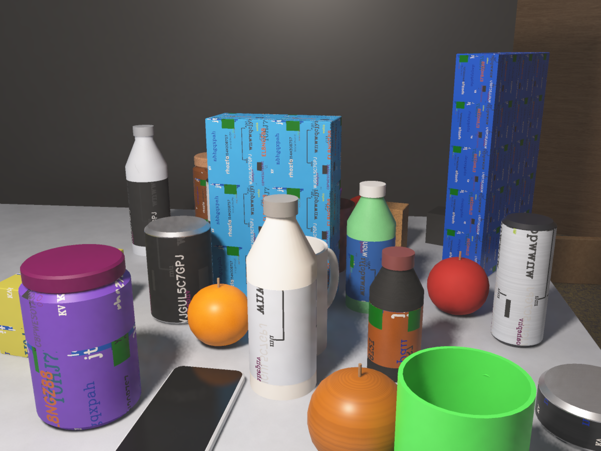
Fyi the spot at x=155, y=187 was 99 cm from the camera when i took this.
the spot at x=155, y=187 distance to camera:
99 cm
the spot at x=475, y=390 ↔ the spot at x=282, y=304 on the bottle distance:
19.4 cm
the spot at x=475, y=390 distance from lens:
47.3 cm
